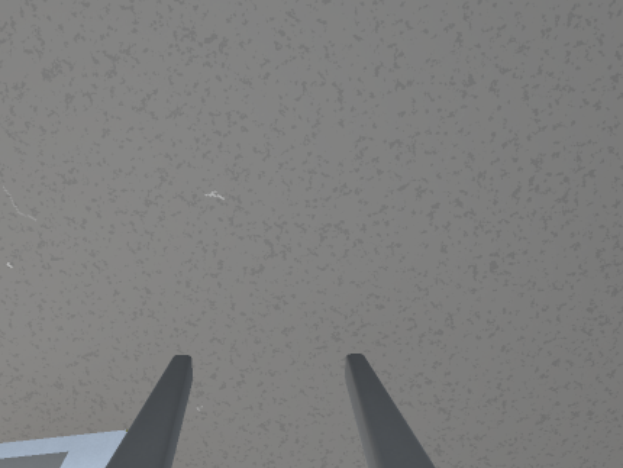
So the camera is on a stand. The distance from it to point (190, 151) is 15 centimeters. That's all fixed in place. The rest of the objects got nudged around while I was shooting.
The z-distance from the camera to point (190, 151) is 15 centimeters.
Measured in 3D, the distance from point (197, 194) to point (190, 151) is 1.6 centimeters.
